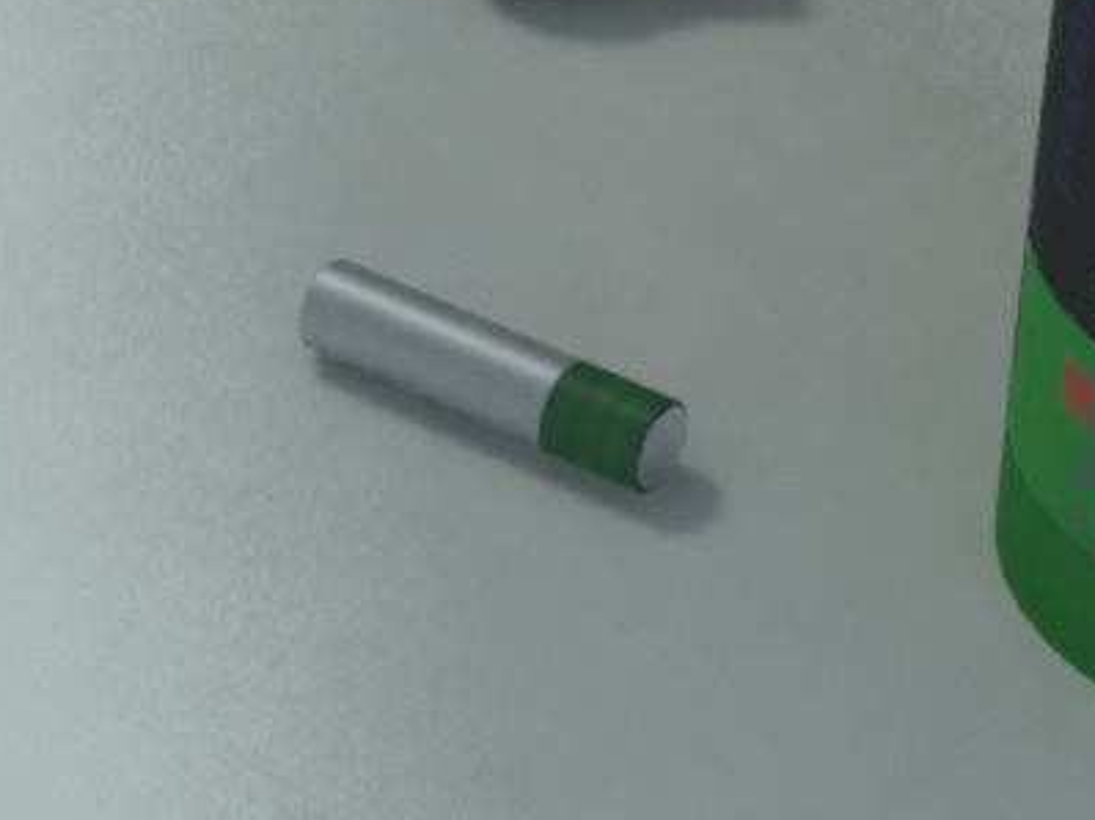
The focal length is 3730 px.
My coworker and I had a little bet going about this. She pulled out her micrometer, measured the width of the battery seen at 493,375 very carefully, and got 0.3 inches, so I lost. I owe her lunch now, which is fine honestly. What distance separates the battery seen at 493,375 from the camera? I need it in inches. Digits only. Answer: 11.6
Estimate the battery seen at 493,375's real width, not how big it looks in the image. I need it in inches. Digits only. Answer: 0.3
